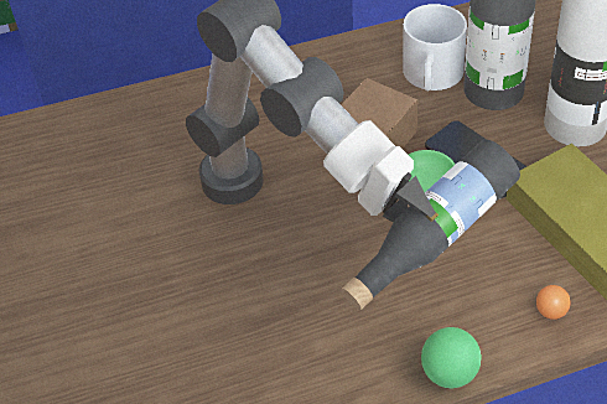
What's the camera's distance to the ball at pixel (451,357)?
About 1108mm from the camera.
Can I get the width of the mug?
Around 88mm, I'd say.
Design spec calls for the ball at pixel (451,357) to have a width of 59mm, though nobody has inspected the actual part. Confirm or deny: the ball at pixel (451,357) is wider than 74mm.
Nope
